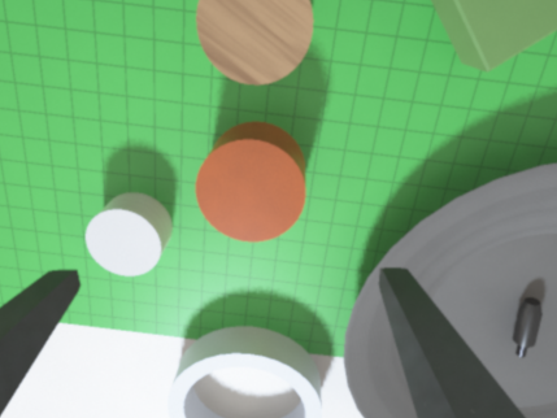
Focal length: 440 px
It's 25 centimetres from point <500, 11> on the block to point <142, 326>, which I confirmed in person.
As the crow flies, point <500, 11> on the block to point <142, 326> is 25 centimetres.
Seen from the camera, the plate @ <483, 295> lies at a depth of 24.9 centimetres.
